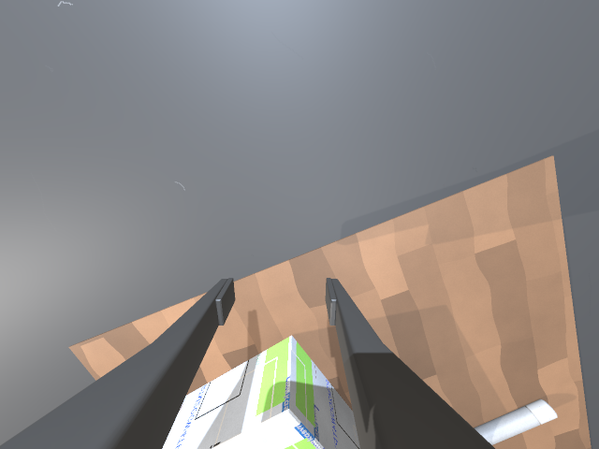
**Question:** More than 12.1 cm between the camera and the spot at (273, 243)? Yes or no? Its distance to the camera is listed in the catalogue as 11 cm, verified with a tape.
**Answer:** No

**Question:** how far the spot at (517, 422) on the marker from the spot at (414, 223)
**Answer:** 14 cm

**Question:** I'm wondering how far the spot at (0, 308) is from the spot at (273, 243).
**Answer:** 15.2 cm

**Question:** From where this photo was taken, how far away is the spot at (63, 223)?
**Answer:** 10.7 cm

